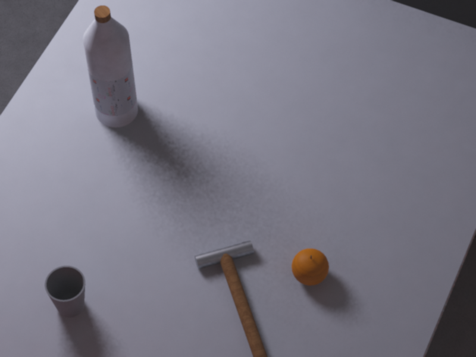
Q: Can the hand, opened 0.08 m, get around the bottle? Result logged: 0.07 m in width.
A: Yes.
